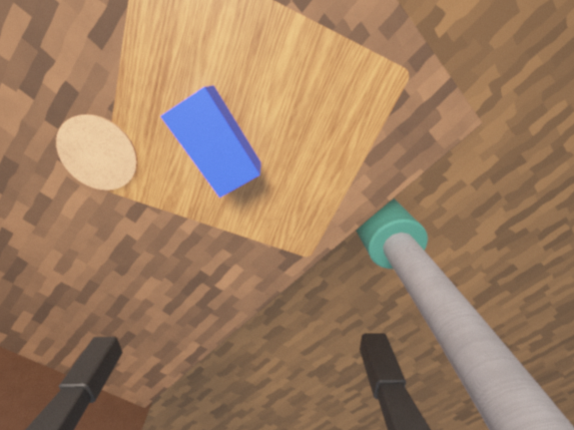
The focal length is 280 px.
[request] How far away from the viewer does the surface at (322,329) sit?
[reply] 1.584 m
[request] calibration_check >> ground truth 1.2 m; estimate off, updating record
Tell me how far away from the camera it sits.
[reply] 1.2 m
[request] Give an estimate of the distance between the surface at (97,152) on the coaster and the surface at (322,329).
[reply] 1.134 m
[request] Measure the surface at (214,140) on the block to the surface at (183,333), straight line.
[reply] 0.294 m
